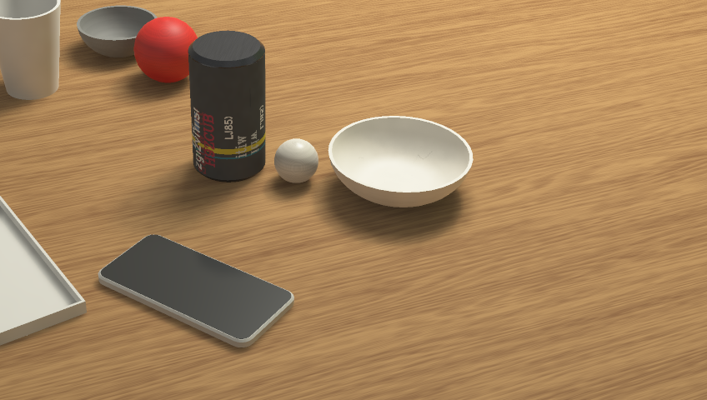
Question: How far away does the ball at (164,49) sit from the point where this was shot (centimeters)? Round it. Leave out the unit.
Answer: 113

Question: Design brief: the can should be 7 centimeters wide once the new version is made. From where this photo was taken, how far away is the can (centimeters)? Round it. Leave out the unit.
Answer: 98

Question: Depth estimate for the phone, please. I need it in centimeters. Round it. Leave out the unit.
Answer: 89

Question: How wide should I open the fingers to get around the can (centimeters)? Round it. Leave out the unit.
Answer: 6

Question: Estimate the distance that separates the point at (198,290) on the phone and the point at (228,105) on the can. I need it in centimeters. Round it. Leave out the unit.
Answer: 18

